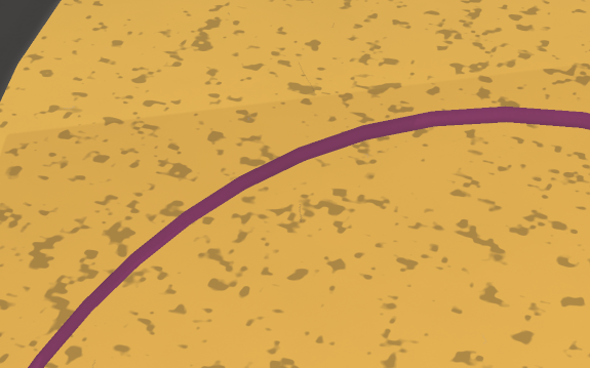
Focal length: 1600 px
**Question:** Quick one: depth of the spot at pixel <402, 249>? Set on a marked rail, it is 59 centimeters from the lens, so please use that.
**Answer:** 59 centimeters

